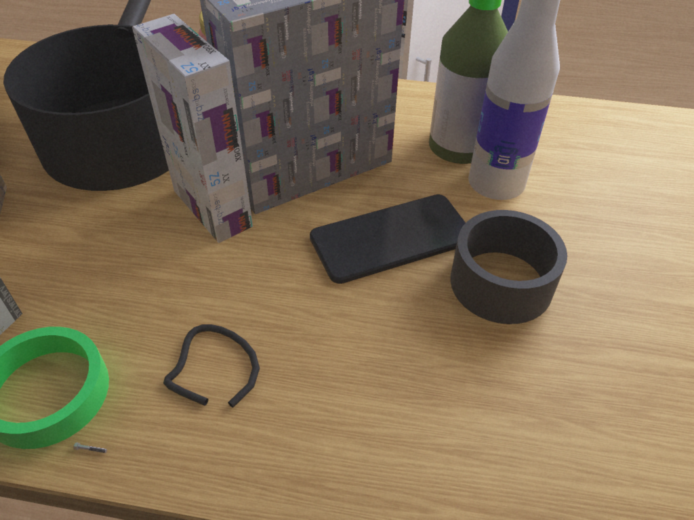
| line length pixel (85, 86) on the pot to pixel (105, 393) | 403 millimeters |
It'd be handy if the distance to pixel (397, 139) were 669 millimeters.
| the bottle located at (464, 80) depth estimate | 611 millimeters |
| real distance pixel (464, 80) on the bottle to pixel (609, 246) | 212 millimeters |
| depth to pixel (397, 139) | 713 millimeters |
